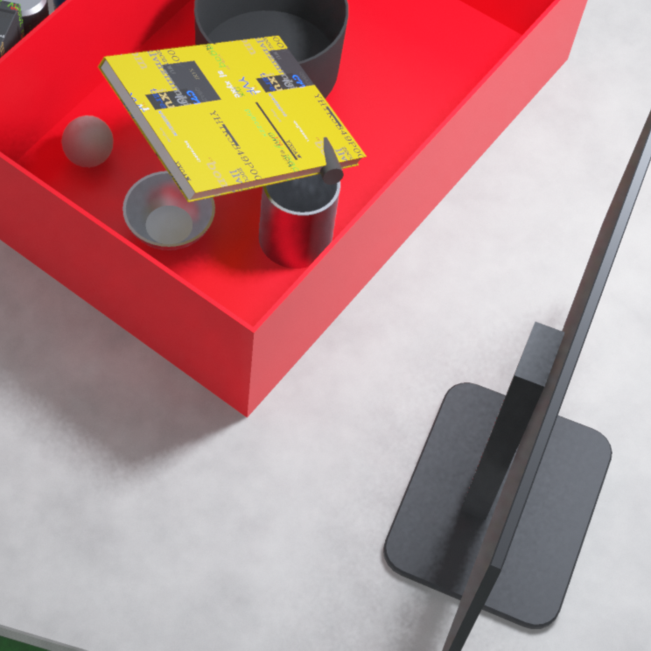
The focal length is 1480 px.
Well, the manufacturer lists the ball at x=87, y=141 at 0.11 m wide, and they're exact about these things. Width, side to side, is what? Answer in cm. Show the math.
Actual size ≈ 11.0 cm (from the question)
No estimate is needed, so the answer is 11.0 cm.
